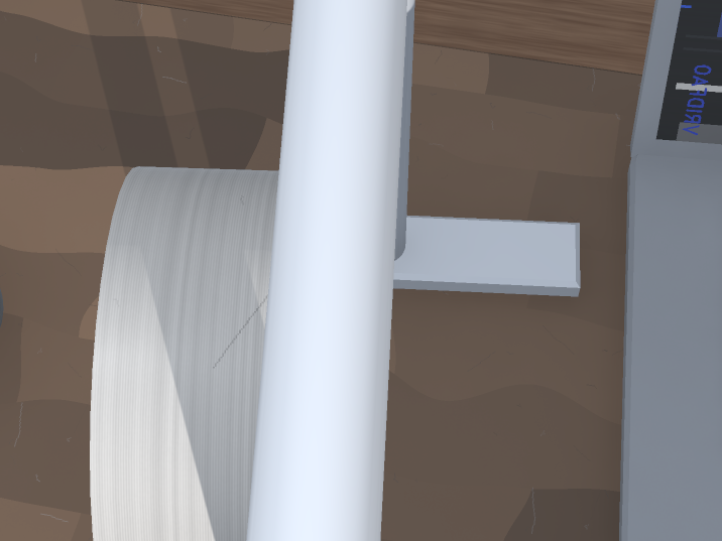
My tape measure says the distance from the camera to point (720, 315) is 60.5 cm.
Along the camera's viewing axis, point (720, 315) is 60.5 cm out.
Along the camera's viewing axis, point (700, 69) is 60.6 cm out.
